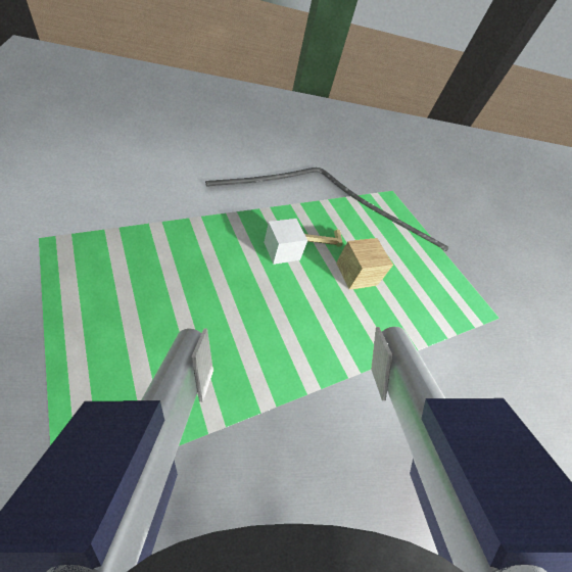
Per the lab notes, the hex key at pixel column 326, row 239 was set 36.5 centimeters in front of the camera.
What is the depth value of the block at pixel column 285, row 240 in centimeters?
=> 31.7 centimeters.
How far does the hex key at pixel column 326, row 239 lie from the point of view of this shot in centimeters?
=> 36.5 centimeters.
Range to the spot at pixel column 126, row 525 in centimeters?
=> 7.3 centimeters.
